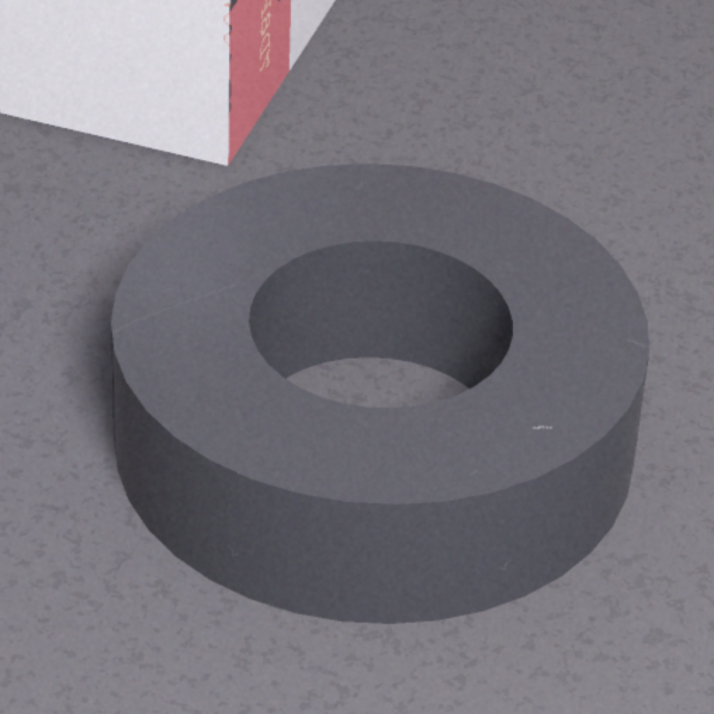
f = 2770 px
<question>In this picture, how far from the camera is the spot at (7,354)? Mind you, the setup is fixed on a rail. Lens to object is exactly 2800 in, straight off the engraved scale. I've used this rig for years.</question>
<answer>Roughly 14 in. The 2800 in figure must have the wrong number or unit.</answer>
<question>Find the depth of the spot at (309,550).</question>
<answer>Approx. 12.4 in</answer>
